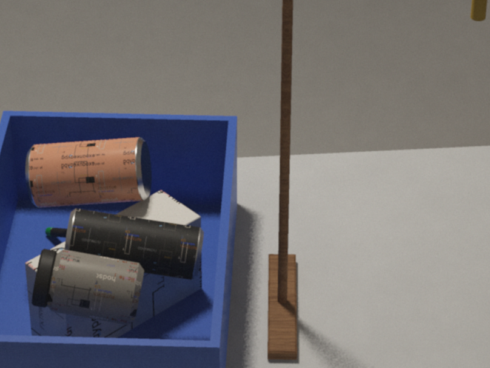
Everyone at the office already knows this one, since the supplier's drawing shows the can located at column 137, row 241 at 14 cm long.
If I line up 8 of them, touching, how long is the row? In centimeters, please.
112
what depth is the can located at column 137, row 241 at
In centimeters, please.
176
